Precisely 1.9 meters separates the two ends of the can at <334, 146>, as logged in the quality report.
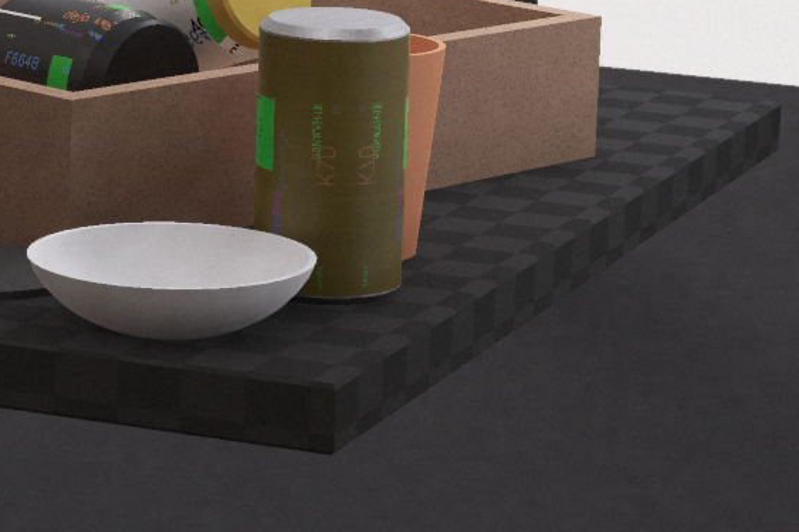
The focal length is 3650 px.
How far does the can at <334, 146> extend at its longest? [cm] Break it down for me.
1.9 meters can't be right, so I'll go by the picture.
Depth ≈ 159.3 cm
Opposite edges: (326, 304), (335, 8)
Size in pixels = sqrt((335 - 326)^2 + (304 - 8)^2) = 296 px
Actual size = depth * size in pixels / focal length = 159.3 * 296 / 3650 = 12.9 cm
